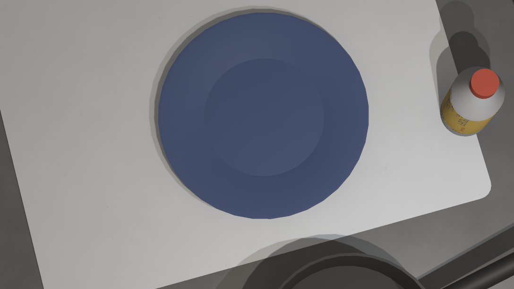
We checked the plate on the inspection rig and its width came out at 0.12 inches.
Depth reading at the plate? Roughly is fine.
52 inches

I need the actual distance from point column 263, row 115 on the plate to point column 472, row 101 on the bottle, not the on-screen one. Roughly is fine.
10 inches

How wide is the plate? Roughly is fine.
Roughly 10 inches. The 0.12 inches figure must have the wrong number or unit.

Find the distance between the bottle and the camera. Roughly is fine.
47 inches

